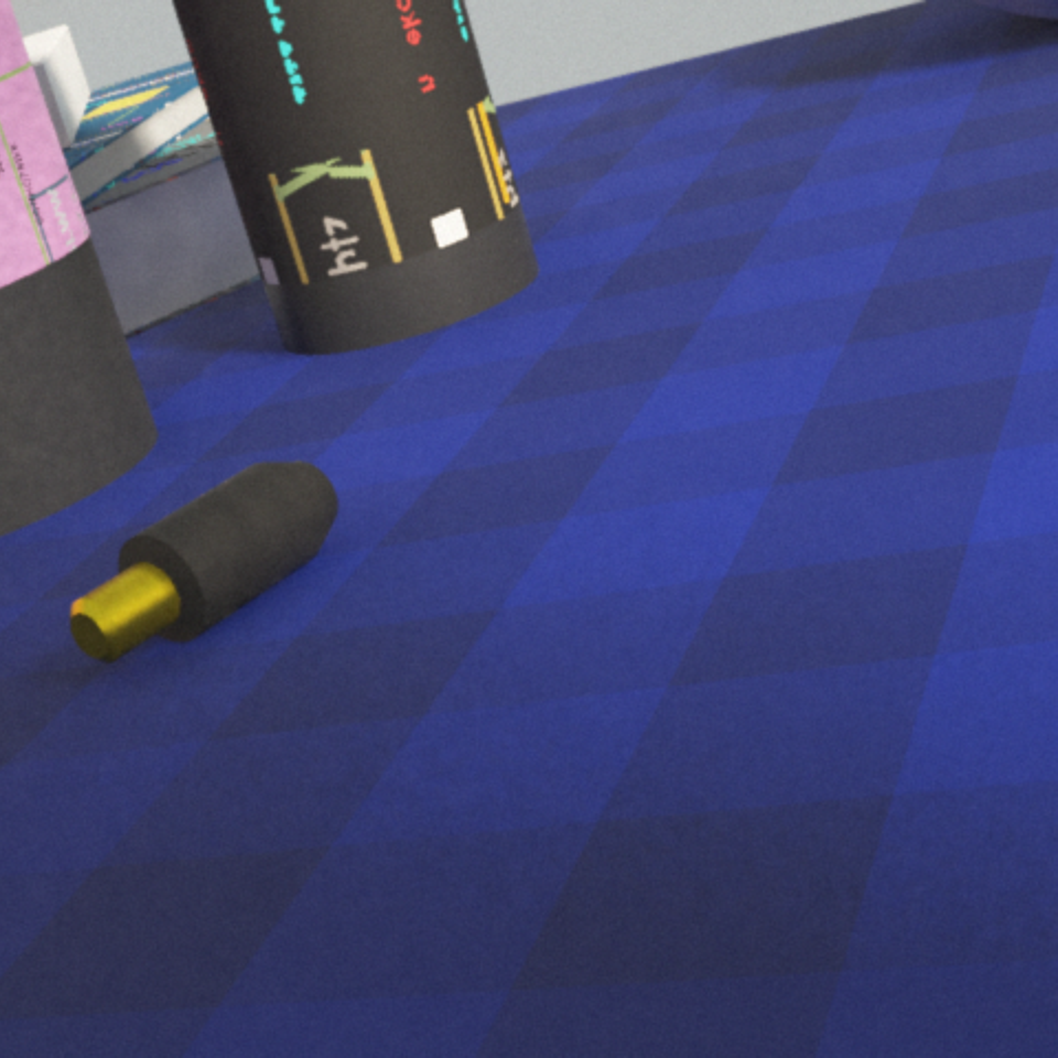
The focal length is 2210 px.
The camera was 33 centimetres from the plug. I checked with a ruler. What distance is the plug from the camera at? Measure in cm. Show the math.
Depth = 33.0 cm (as stated)
No estimate is needed, so the answer is 33.0 cm.
